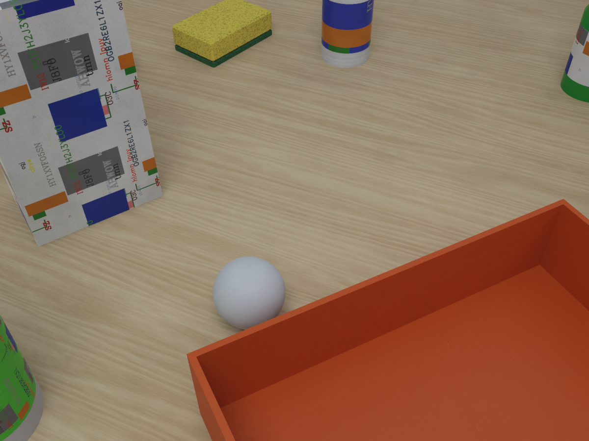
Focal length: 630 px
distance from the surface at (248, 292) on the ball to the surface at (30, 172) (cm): 16.2
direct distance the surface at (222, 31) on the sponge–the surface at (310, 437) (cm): 40.4
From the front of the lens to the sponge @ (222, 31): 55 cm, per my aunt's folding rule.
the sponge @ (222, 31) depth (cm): 55
